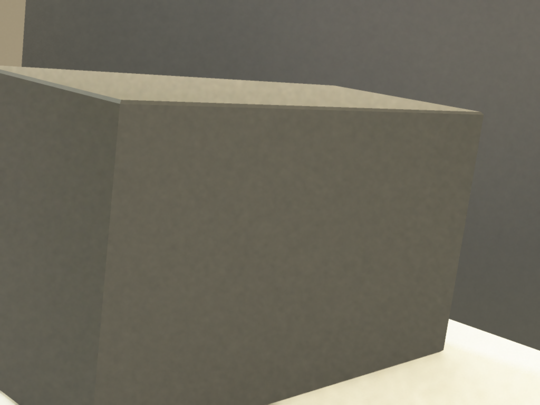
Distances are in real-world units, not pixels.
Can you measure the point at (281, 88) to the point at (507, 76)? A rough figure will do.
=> 10 inches
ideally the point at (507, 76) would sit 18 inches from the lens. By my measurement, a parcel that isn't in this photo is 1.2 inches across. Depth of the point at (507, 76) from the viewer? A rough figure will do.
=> 20 inches
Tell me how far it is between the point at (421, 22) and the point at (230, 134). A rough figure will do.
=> 14 inches
